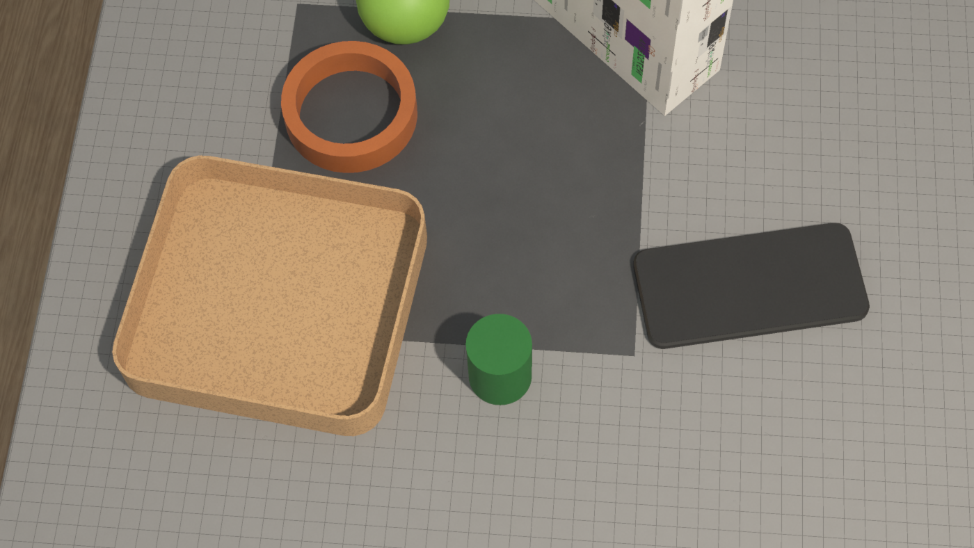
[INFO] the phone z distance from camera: 1155 mm
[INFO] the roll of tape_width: 96 mm
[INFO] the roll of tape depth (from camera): 1235 mm
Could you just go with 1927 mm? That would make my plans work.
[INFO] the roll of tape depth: 1235 mm
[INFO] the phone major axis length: 154 mm
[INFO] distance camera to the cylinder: 1086 mm
